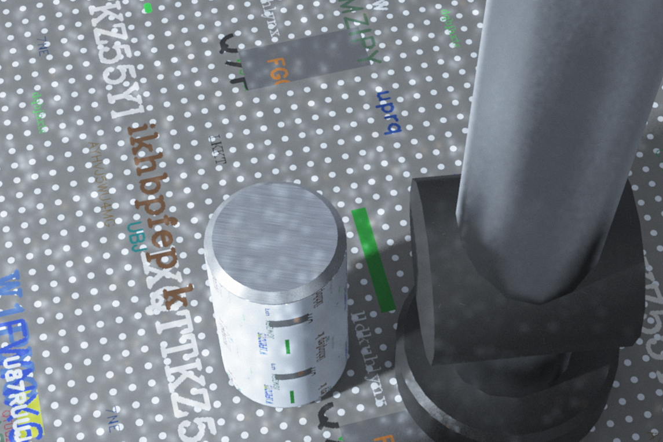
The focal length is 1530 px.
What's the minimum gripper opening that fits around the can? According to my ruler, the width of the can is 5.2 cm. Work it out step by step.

True size: about 5.2 cm (given)
Answer: 5.2 cm
